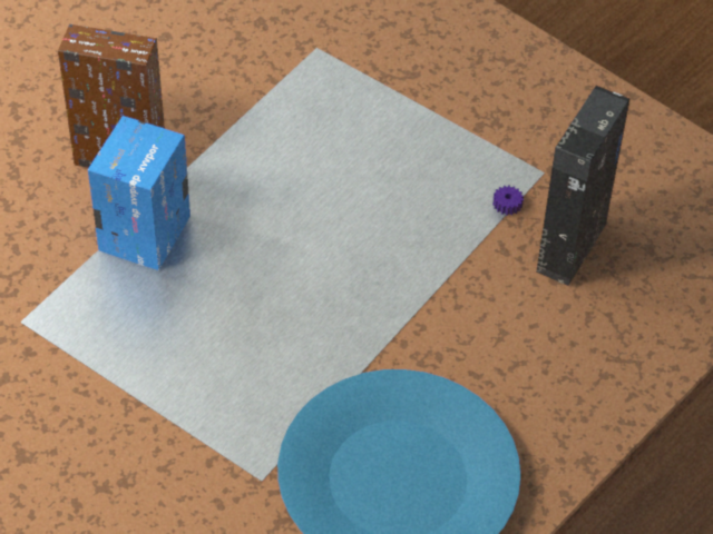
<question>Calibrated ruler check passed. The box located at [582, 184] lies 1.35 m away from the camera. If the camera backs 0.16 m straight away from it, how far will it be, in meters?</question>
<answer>1.51 m</answer>
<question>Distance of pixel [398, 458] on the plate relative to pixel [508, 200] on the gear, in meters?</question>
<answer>around 0.25 m</answer>
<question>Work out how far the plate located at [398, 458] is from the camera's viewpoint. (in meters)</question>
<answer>around 1.34 m</answer>
